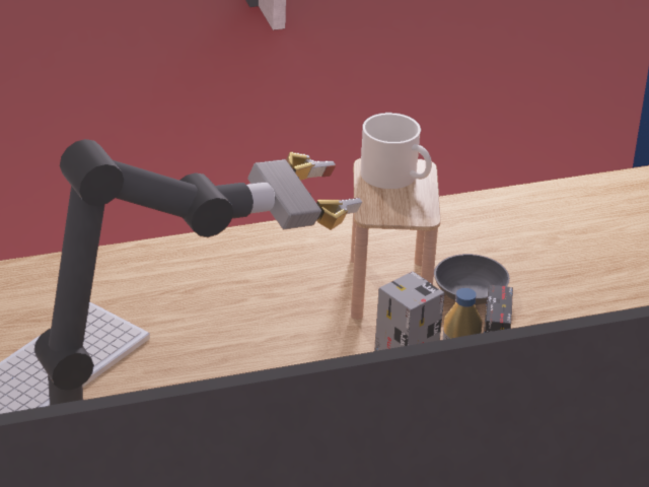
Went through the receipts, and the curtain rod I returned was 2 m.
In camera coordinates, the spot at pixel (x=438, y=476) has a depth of 2.2 m.
